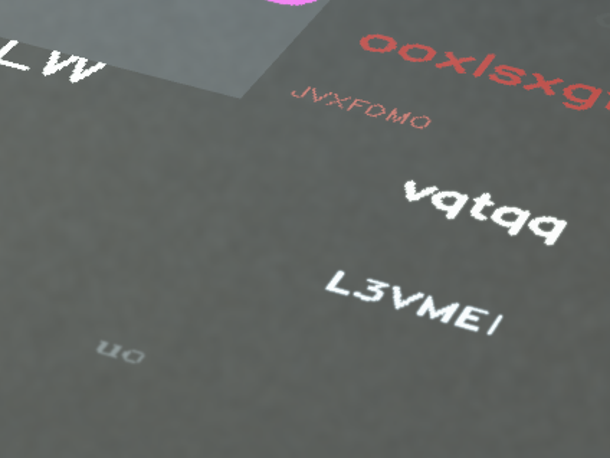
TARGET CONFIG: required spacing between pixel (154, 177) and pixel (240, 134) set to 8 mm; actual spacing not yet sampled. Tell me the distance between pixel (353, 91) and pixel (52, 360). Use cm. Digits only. 4.7
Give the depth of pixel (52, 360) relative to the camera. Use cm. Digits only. 20.1
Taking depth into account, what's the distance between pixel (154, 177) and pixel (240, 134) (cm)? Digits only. 1
